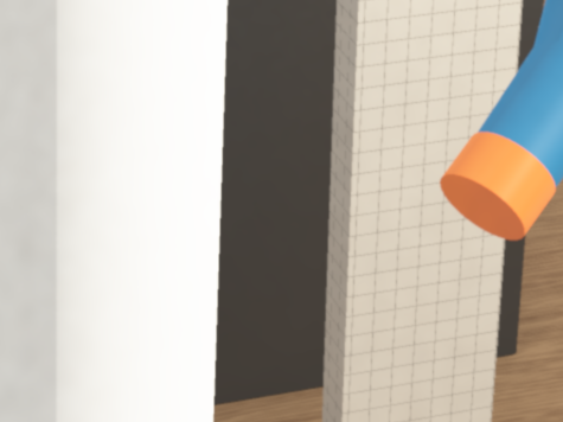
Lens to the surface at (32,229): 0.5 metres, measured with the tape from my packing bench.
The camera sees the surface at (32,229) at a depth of 0.5 metres.
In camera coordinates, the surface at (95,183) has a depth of 0.498 metres.
